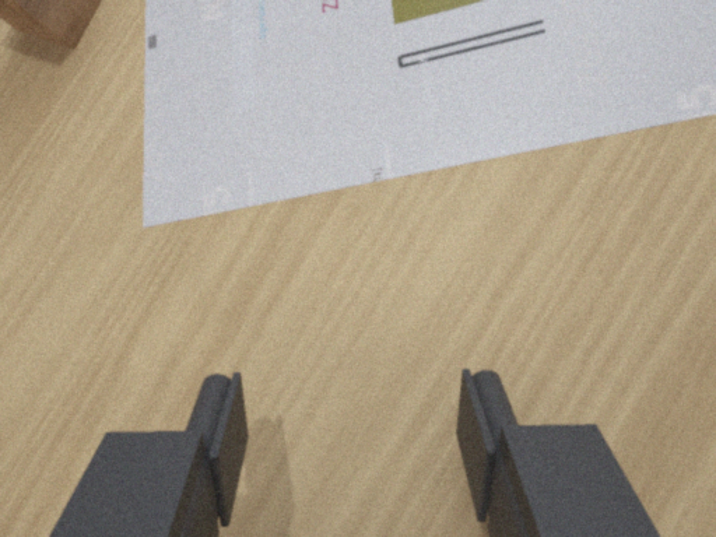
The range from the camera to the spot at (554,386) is 12.9 centimeters.
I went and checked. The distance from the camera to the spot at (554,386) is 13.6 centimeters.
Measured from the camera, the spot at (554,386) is 13.6 centimeters away.
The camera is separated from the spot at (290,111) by 17.5 centimeters.
